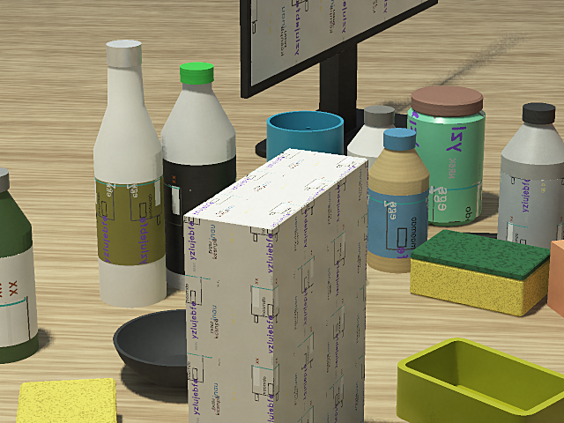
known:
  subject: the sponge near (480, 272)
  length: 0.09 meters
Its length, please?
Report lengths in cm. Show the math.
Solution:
Physical size = 9.0 cm (given)
So the length is 9.0 cm.
